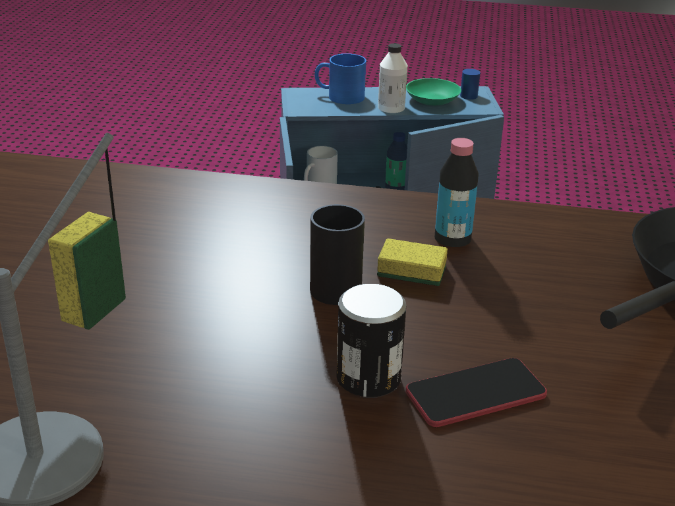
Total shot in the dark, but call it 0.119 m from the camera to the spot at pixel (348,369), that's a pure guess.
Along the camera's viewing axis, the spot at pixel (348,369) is 1.053 m out.
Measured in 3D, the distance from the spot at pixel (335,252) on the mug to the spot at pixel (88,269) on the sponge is 0.327 m.
